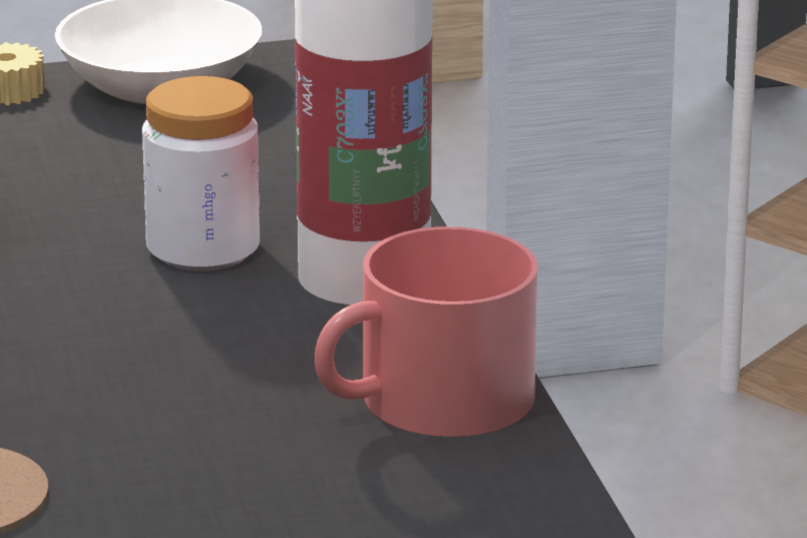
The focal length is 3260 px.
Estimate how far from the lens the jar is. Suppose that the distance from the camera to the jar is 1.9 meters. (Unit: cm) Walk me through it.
Distance from the camera ≈ 190.0 cm (your figure)
There's nothing to calculate: the depth is 190.0 cm.
